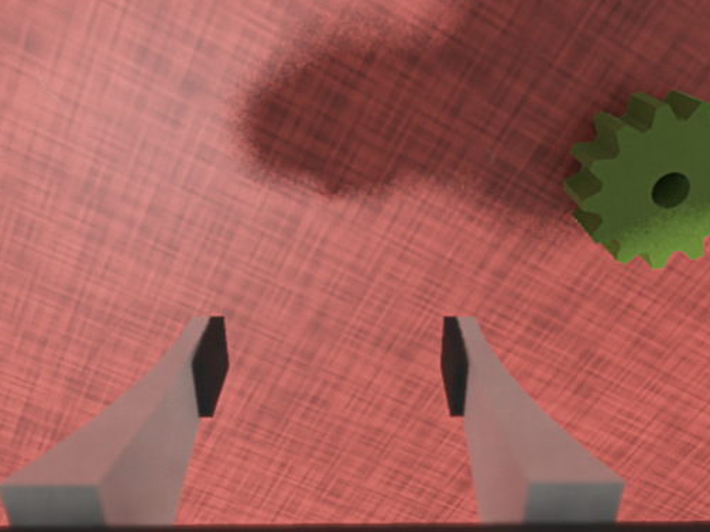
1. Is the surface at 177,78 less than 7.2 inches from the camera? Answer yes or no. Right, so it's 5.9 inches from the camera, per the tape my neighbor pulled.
Yes.
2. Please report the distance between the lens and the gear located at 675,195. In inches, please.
6 inches.
